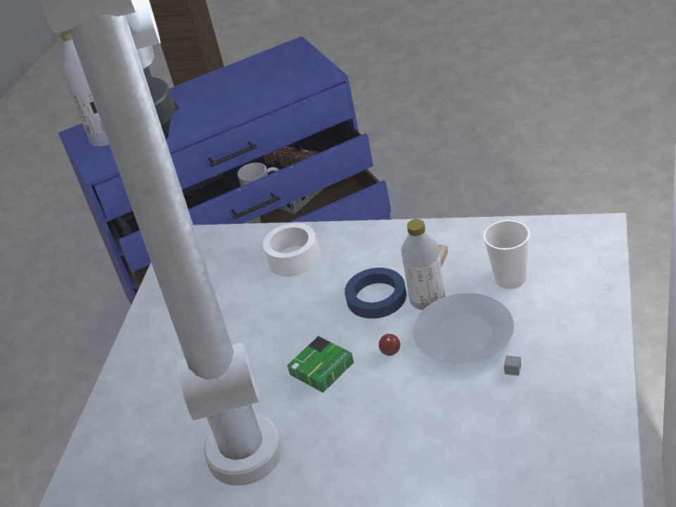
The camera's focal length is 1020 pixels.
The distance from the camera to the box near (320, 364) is 1.72 m.
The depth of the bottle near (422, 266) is 1.75 m.
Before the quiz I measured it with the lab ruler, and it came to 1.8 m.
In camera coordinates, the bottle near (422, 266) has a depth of 1.8 m.
